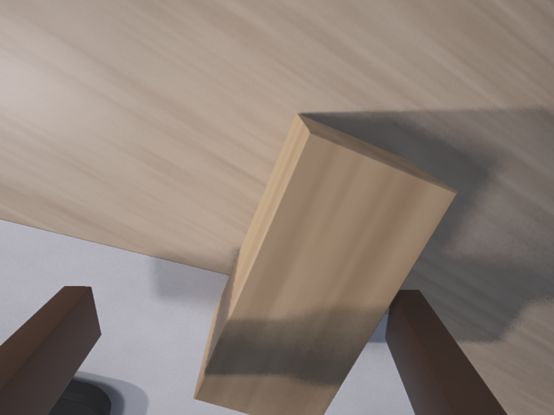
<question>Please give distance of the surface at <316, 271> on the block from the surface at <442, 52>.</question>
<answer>7.1 cm.</answer>
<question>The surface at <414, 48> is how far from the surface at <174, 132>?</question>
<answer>7.3 cm.</answer>
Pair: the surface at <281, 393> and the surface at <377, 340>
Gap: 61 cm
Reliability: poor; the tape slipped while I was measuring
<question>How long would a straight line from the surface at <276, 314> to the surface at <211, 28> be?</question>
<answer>7.7 cm.</answer>
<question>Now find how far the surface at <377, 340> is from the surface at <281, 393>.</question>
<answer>5.4 cm.</answer>
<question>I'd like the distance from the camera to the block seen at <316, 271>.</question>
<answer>8.1 cm.</answer>
